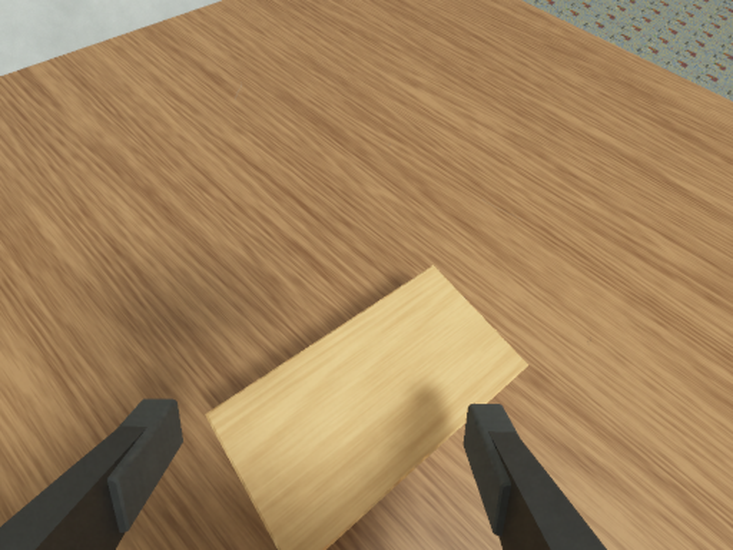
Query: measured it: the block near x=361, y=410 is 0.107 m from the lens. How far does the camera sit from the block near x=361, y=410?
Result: 0.107 m
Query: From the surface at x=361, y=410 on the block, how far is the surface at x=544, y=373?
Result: 0.076 m
